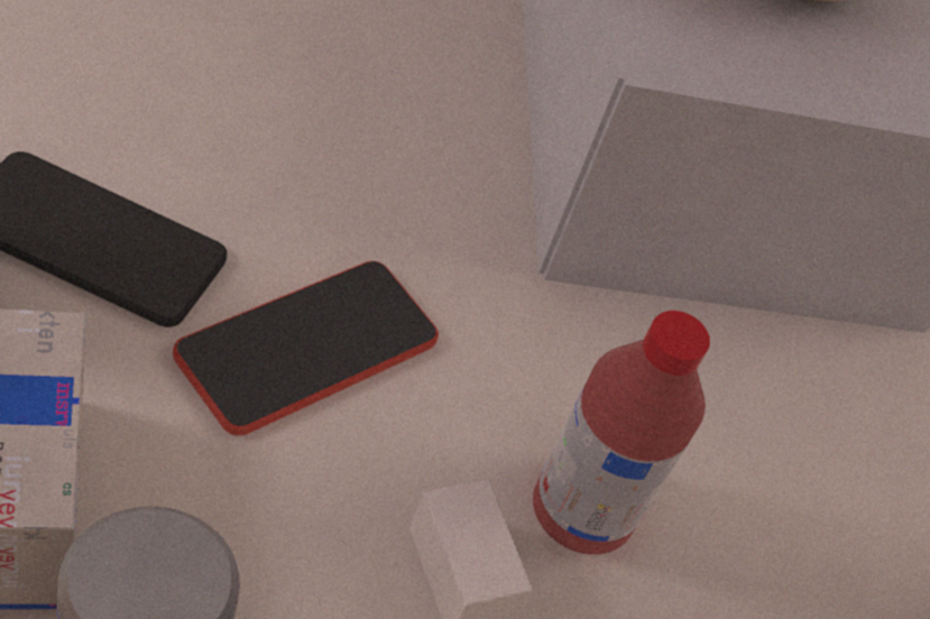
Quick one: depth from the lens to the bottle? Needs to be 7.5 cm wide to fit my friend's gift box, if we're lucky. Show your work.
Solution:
Actual span ≈ 5.9 cm
Edge pixels: (577, 400), (676, 460)
Span in pixels = √((676 - 577)² + (460 - 400)²) = 116 px
Focal length ≈ 1440 px
Depth = focal length · actual span / span in pixels = 1440 · 5.9 / 116 = 73.2 cm
